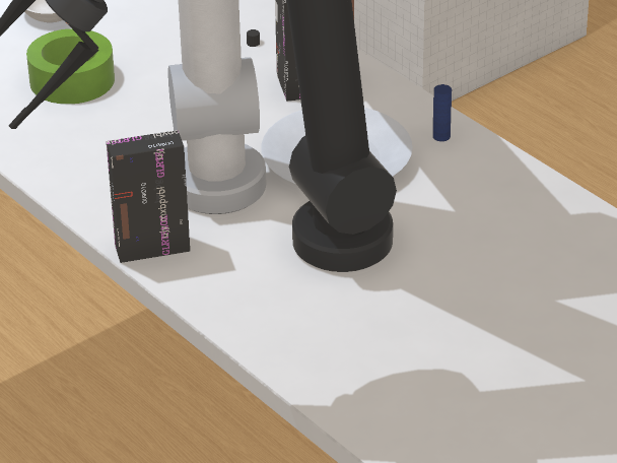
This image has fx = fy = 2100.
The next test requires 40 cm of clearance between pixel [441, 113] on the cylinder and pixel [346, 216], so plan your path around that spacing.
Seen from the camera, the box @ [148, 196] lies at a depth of 249 cm.
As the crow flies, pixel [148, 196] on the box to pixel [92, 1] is 38 cm.
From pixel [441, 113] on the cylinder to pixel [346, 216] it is 30 cm.
